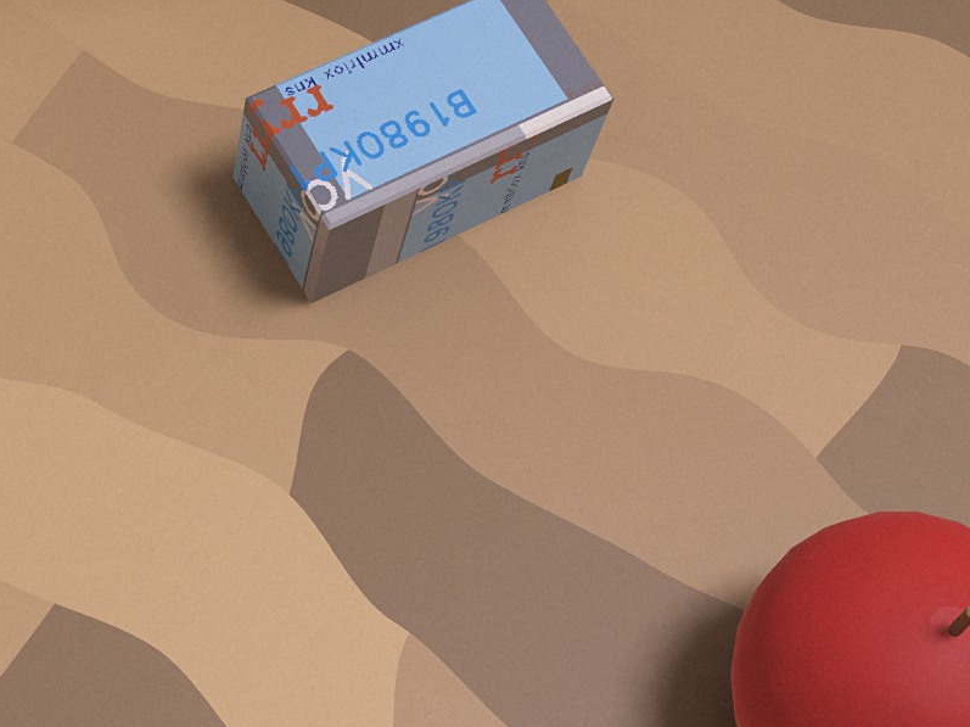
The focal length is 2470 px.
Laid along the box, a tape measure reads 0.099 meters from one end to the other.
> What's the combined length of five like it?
0.495 meters
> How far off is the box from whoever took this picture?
0.65 meters
